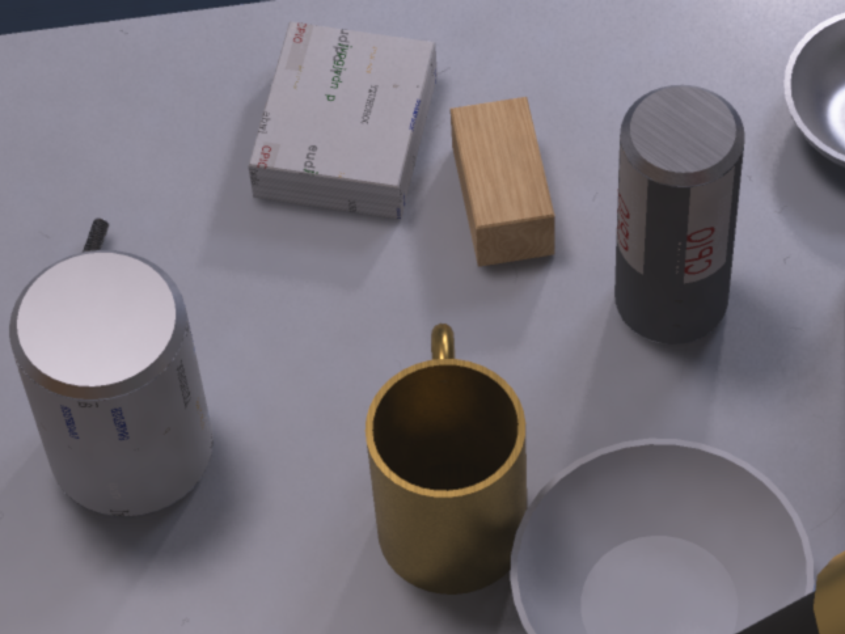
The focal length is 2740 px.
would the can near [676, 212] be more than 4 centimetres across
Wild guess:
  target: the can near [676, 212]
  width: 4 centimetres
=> Yes
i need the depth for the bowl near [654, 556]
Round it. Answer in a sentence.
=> The bowl near [654, 556] is at a depth of 121 centimetres.
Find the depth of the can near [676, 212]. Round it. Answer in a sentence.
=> The can near [676, 212] is at a depth of 117 centimetres.
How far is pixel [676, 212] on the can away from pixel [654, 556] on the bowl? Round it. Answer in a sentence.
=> Pixel [676, 212] on the can and pixel [654, 556] on the bowl are 15 centimetres apart.
